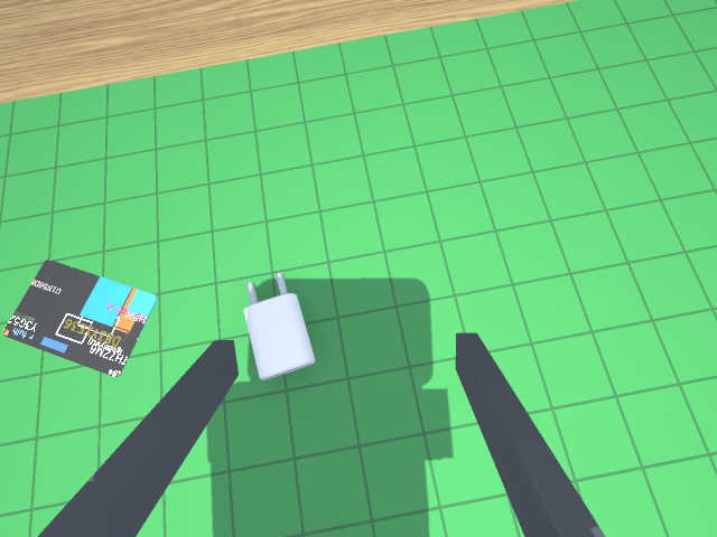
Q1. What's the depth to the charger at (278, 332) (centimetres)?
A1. The charger at (278, 332) sits about 21.9 cm away.

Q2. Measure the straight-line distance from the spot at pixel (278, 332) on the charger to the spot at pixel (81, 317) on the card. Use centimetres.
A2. approx 13.4 cm

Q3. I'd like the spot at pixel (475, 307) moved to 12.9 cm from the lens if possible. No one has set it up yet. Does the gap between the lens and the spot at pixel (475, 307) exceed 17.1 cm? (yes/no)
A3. yes

